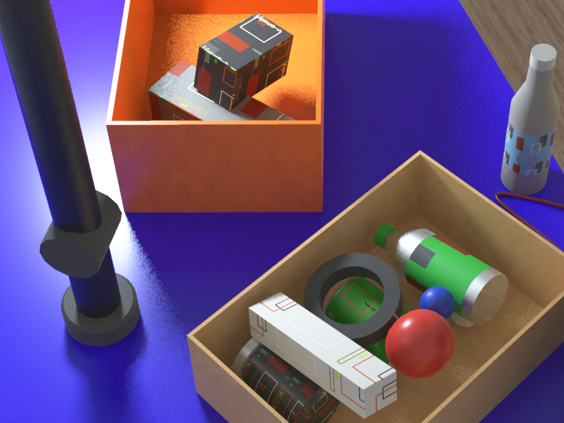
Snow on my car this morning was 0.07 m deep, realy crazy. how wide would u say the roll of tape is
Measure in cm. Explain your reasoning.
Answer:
Depth ~ 149.7 cm
Edges: (318, 267), (396, 320)
Size in pixels = sqrt((396 - 318)**2 + (320 - 267)**2) = 94 px
Focal length ~ 1300 px
Real size = depth * size in pixels / focal length = 149.7 * 94 / 1300 = 10.8 cm
